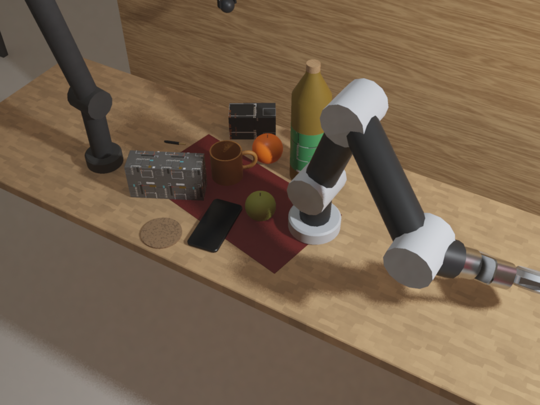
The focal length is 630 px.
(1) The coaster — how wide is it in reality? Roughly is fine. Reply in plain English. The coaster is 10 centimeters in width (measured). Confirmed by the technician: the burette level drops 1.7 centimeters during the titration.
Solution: The coaster has a width of 10 centimeters.
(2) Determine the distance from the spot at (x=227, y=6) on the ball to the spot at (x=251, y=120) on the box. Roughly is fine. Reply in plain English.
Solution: From the spot at (x=227, y=6) on the ball to the spot at (x=251, y=120) on the box it is 35 centimeters.
